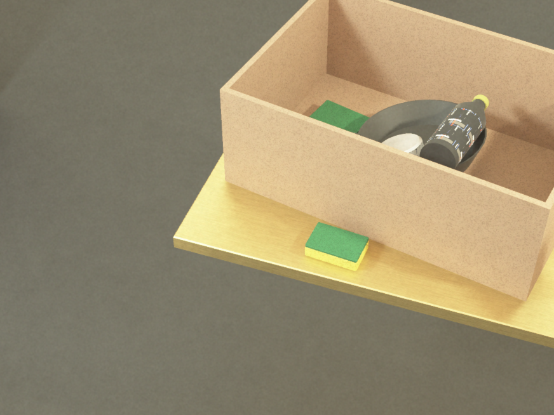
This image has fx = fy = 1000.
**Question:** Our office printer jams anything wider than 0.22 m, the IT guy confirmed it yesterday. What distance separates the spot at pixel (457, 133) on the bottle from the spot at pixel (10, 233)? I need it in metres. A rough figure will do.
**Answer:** 1.4

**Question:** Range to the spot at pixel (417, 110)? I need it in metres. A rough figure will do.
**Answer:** 1.9

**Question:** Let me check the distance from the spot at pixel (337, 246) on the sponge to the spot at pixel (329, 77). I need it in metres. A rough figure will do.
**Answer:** 0.5

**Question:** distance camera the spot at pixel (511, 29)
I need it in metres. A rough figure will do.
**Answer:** 3.3

